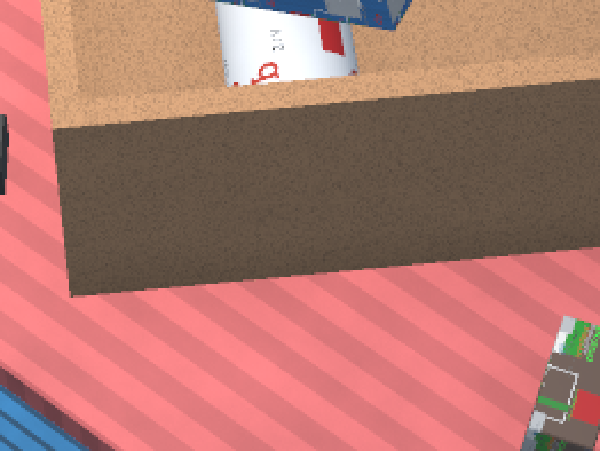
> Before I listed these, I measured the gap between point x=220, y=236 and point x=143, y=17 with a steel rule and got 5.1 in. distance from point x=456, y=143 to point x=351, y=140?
1.5 in.
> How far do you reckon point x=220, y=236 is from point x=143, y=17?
5.1 in.
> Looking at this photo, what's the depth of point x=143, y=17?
35.8 in.
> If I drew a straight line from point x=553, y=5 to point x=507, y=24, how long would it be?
0.8 in.
